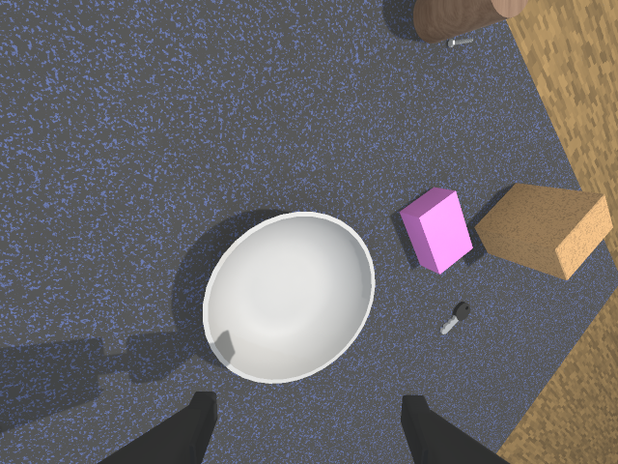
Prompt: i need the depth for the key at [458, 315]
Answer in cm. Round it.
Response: It's roughly 34 centimetres from the lens.

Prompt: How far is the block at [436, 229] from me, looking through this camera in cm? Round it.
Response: The depth is 27 centimetres.

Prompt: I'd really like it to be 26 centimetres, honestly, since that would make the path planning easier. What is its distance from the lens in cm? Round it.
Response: It's about 27 centimetres away.

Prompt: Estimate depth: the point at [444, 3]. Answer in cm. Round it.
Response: I'd say 22 centimetres.

